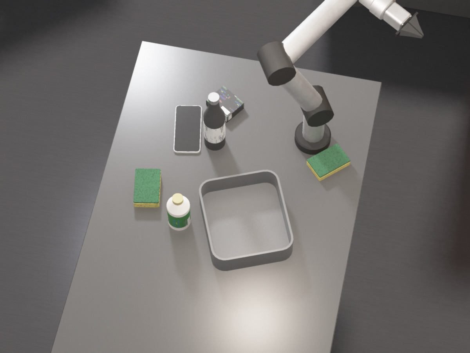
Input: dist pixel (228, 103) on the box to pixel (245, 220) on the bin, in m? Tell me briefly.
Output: About 0.37 meters apart.
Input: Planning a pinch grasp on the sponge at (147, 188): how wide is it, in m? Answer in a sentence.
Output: My estimate is 0.07 meters.
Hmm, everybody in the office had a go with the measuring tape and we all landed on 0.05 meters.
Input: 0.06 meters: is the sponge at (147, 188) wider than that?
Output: No.
